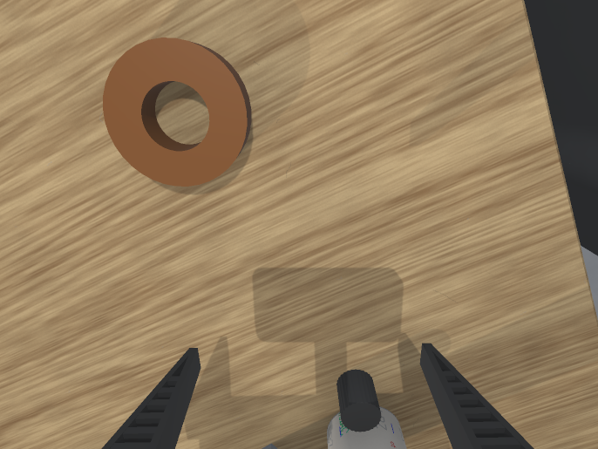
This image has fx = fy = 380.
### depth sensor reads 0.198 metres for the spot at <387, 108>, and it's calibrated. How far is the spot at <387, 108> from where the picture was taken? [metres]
0.198

